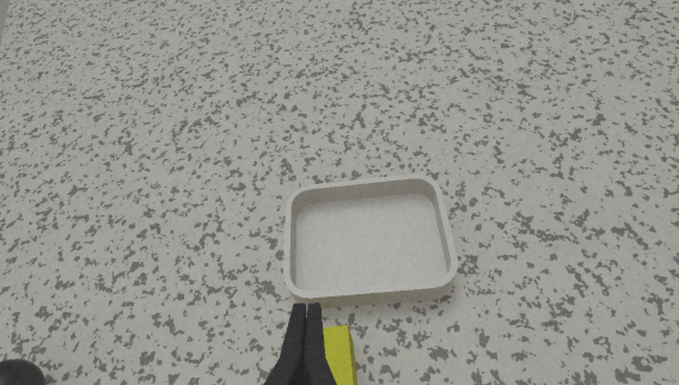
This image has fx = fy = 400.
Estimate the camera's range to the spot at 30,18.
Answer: 53.7 centimetres
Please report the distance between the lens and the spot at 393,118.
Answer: 35.5 centimetres
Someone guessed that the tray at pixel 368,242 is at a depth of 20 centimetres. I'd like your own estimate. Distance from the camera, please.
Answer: 28.7 centimetres
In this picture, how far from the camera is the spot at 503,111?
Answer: 34.5 centimetres
